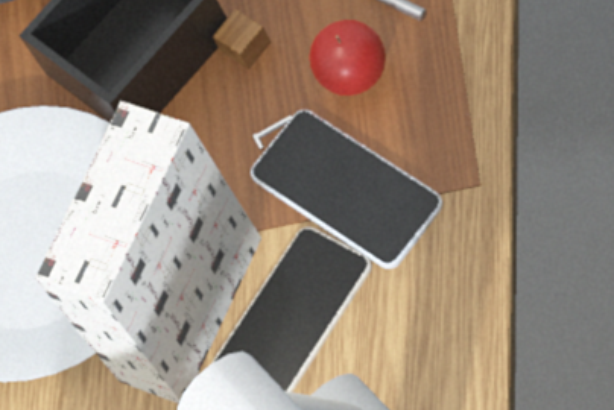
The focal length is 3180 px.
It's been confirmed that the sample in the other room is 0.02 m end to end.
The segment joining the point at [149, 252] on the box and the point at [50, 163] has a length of 0.29 m.
